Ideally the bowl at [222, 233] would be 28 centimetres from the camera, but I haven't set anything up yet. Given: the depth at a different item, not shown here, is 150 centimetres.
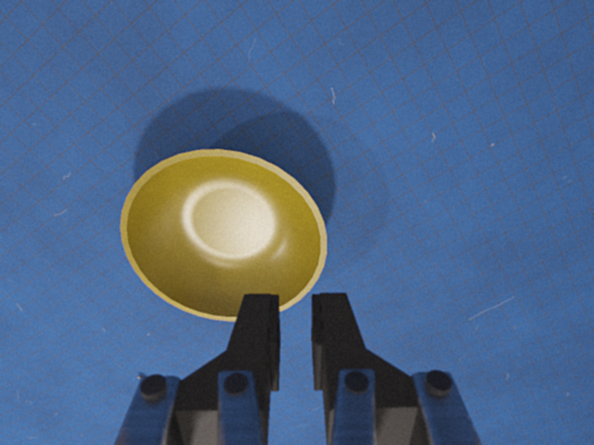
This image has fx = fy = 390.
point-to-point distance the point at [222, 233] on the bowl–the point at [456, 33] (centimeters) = 14.8
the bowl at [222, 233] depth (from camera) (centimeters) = 21.5
